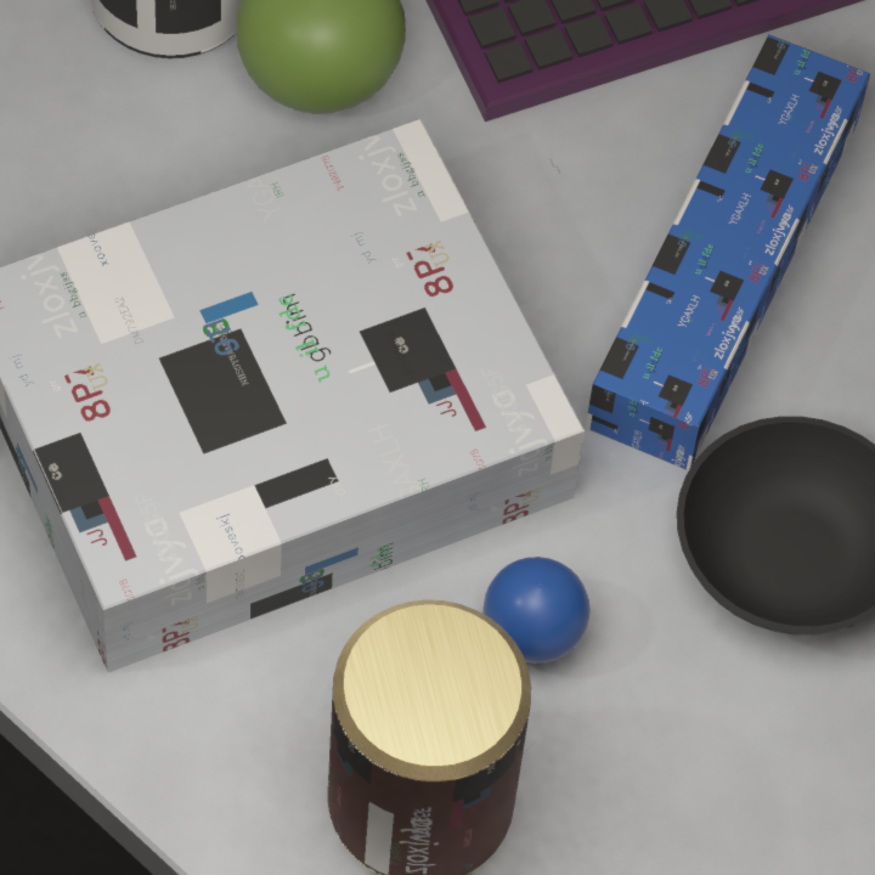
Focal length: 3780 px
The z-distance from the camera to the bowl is 1.55 m.
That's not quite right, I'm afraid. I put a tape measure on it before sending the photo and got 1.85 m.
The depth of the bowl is 1.85 m.
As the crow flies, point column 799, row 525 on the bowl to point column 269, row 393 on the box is 0.27 m.
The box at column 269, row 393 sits 1.81 m from the camera.
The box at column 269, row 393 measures 0.25 m across.
